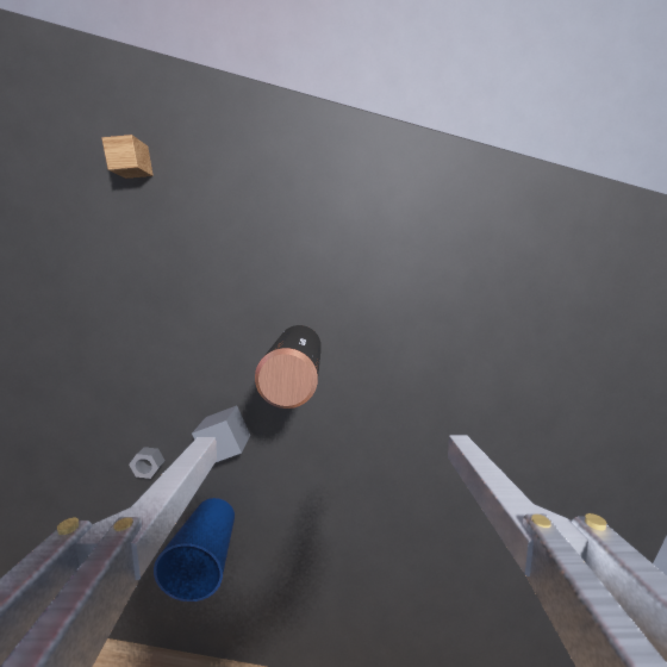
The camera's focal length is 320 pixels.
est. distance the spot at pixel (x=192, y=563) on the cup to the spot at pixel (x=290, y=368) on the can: 317 mm.
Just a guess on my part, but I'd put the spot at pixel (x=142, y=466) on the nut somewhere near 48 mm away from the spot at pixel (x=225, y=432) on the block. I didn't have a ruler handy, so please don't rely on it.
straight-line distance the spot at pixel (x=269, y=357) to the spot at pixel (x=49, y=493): 416 mm.
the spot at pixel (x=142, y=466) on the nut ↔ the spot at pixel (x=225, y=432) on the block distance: 144 mm.
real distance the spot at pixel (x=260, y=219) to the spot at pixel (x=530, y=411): 416 mm.
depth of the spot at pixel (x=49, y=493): 432 mm.
